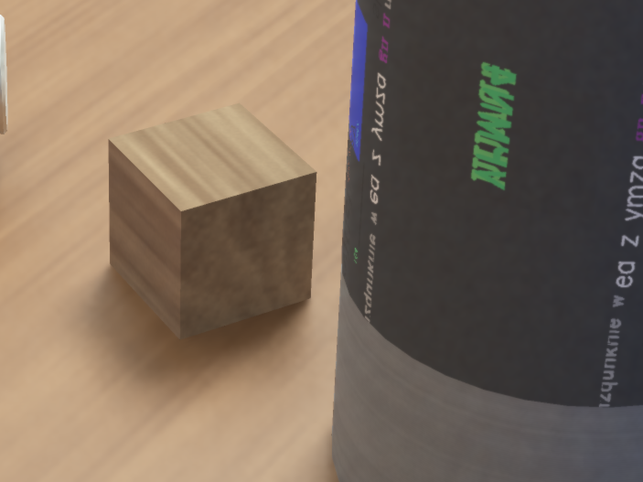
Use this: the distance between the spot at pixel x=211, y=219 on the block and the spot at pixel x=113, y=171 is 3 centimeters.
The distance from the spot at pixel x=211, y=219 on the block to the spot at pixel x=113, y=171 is 3 centimeters.
